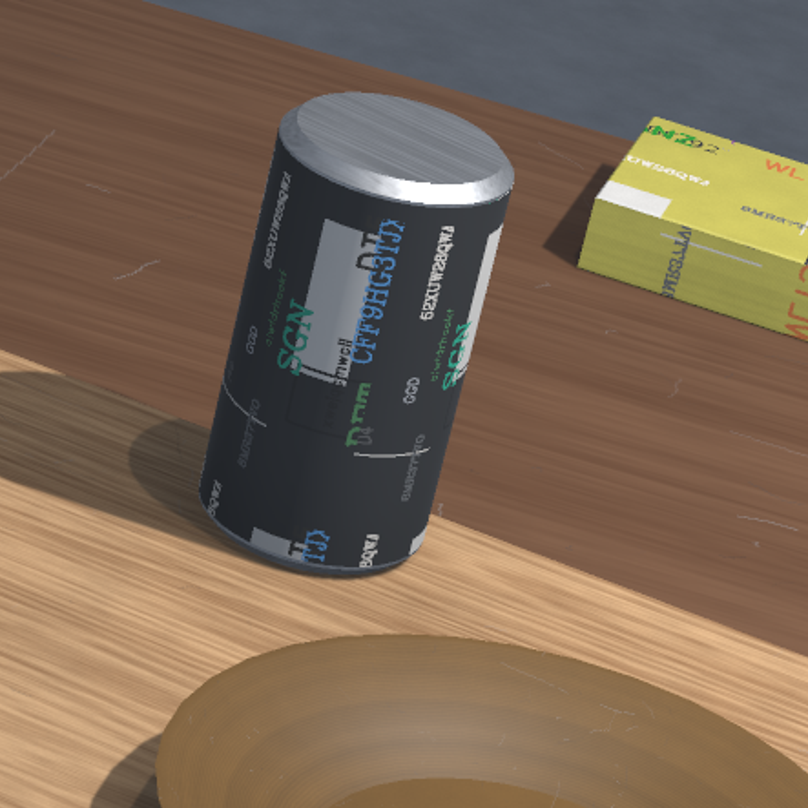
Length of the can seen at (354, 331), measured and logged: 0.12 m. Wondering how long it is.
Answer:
I'll go with the given 0.12 m.
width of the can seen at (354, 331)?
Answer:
0.06 m
